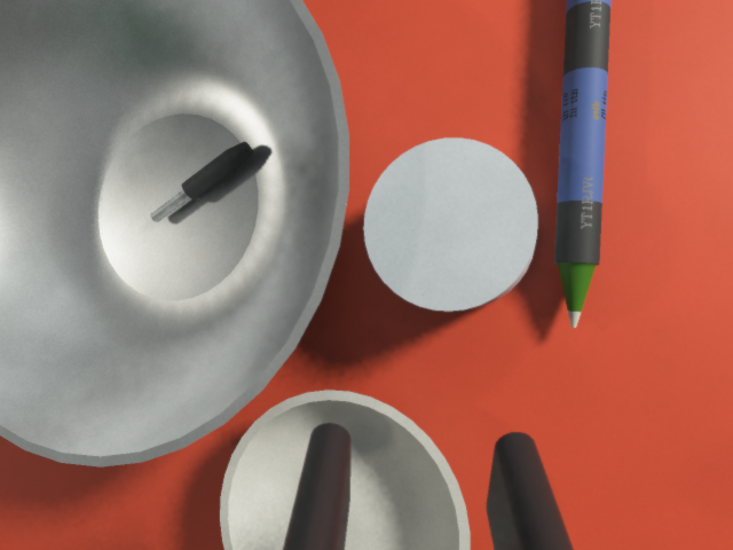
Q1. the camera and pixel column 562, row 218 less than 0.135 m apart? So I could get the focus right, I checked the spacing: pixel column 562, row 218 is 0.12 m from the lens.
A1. yes

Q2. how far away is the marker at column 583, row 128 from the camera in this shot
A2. The depth is 0.118 m.

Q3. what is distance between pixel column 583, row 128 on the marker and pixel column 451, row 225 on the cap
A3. It comes to 0.041 m.

